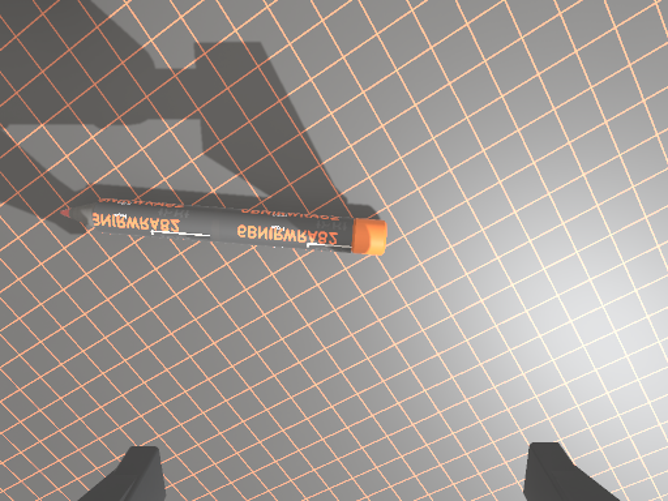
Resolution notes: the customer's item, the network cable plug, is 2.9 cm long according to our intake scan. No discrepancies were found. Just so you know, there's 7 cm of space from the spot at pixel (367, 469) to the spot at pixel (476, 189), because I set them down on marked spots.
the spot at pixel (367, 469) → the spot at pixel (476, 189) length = 7 cm
